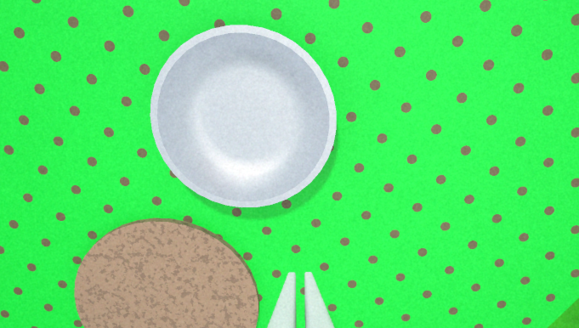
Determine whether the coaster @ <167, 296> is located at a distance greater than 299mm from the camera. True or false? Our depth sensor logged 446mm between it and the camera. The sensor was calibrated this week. true
